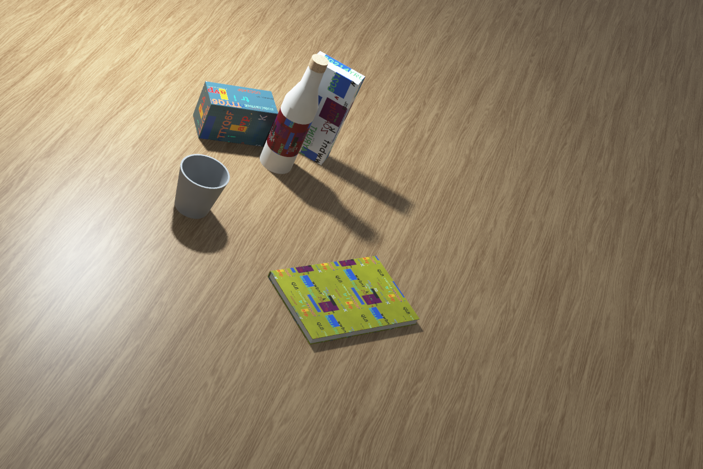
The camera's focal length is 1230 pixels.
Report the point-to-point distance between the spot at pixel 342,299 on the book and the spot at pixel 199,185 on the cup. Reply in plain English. The spot at pixel 342,299 on the book and the spot at pixel 199,185 on the cup are 0.29 metres apart.
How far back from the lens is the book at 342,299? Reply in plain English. The distance between the lens and the book at 342,299 is 1.98 metres.
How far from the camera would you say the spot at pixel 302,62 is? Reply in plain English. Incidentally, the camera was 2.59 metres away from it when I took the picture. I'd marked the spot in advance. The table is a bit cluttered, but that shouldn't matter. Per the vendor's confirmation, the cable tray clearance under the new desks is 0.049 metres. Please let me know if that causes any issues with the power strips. The z-distance from the camera to the spot at pixel 302,62 is 2.59 metres.
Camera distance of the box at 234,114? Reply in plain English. Measured from the camera, the box at 234,114 is 2.25 metres away.
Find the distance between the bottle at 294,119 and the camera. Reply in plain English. The bottle at 294,119 sits 2.2 metres from the camera.
